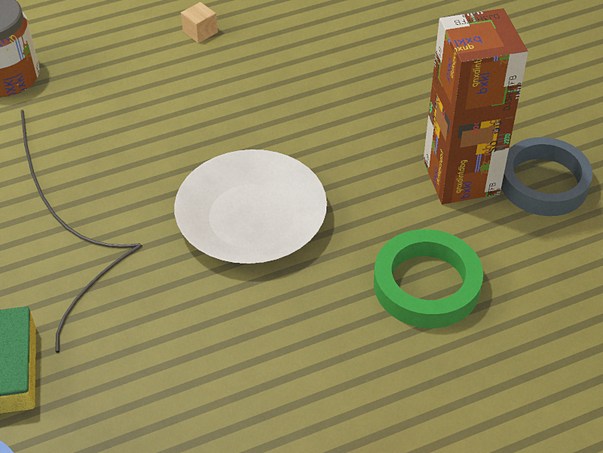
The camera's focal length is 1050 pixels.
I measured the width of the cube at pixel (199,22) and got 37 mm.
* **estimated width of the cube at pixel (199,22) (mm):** 37
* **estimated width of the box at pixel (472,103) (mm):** 72
